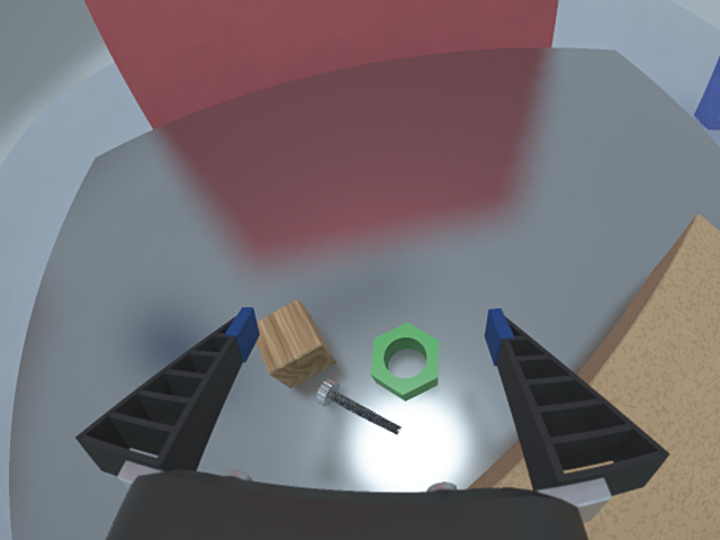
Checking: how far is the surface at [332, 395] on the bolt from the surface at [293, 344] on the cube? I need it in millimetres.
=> 32 millimeters.
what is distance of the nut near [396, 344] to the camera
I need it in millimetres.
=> 179 millimeters.
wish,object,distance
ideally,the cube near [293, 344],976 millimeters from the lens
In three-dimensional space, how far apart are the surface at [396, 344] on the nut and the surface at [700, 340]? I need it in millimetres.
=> 145 millimeters.
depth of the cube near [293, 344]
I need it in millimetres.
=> 169 millimeters.
